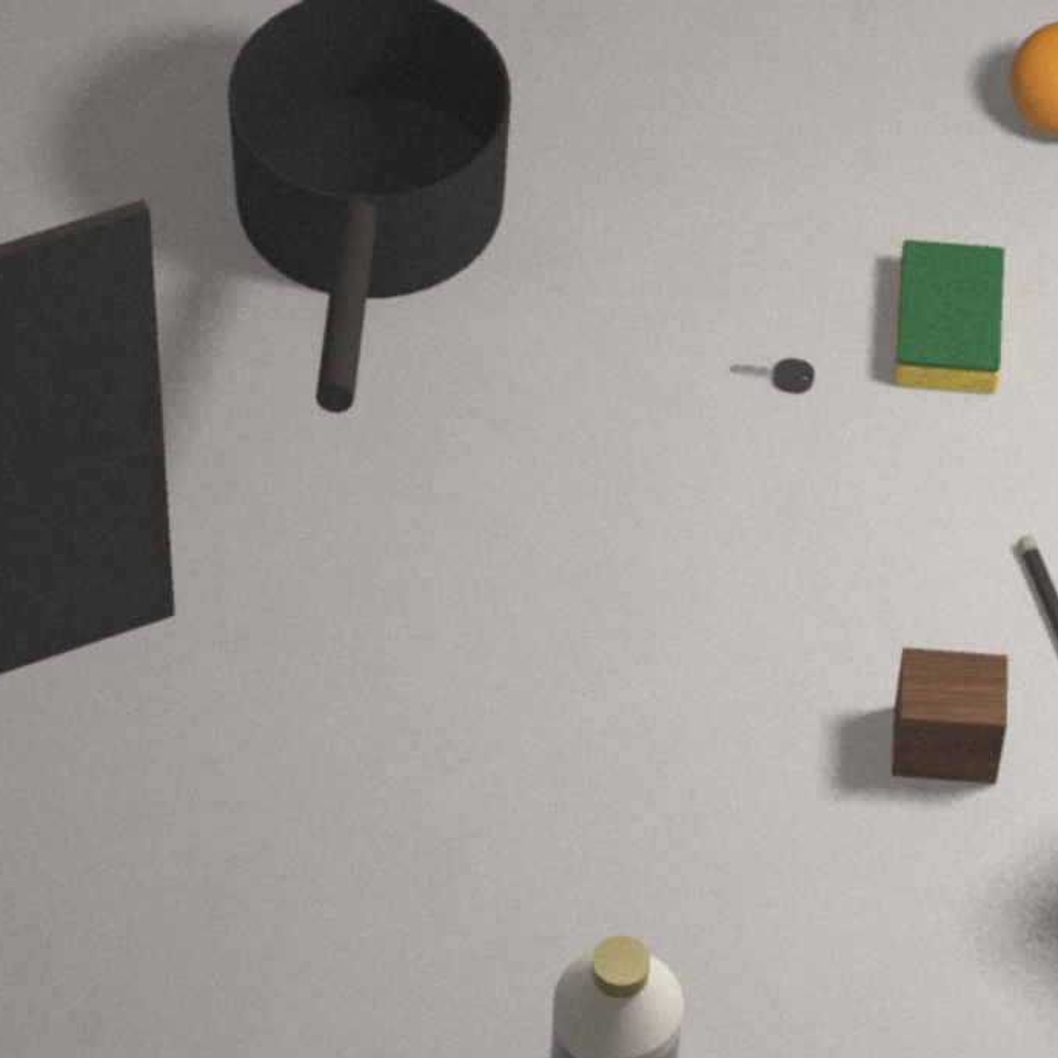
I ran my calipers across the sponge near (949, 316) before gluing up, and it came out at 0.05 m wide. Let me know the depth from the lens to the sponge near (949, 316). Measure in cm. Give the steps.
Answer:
True span ≈ 5.0 cm (as stated)
Edges: (898, 313), (1002, 319)
Span in the image = √((1002 − 898)² + (319 − 313)²) = 104 px
Focal length ≈ 4860 px
Distance from the camera = focal length × true span / span in the image = 4860 × 5.0 / 104 = 233.7 cm
